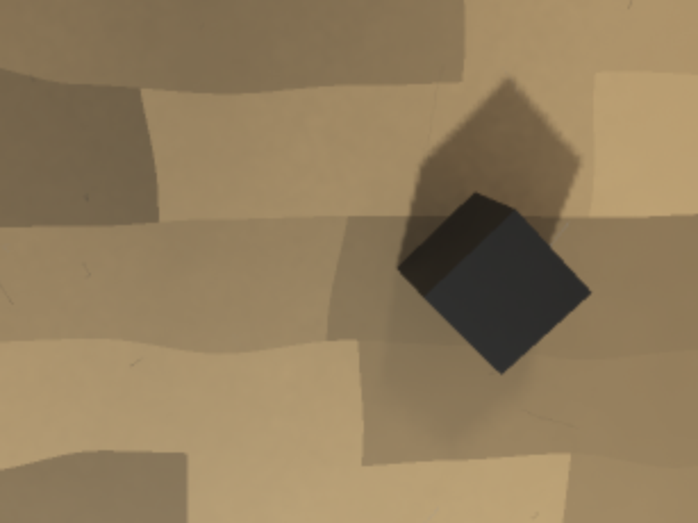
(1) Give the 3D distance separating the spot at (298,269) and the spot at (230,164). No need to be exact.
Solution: They're about 4cm apart.
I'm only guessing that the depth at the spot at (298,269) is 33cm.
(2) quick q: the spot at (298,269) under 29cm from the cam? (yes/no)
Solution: Yes.
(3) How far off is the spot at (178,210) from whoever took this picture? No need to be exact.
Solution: Depth: 22cm.
